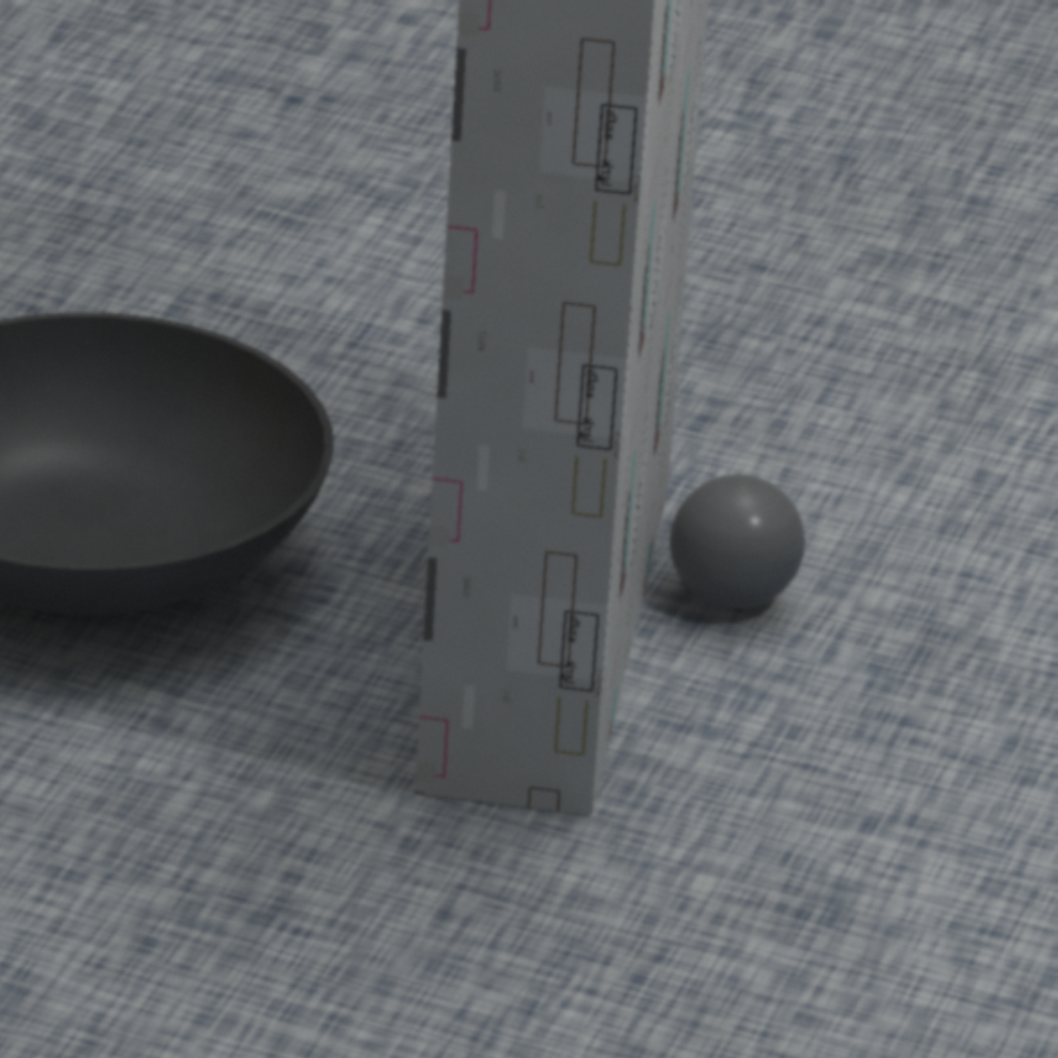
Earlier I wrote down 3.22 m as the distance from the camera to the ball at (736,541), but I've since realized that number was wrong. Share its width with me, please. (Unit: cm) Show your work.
Depth ≈ 186.3 cm
Endpoints: (670, 541), (804, 541)
Span in pixels = 804 - 670 = 134 px
Focal length ≈ 5910 px
True span = depth · span in pixels / focal length = 186.3 · 134 / 5910 = 4.2 cm
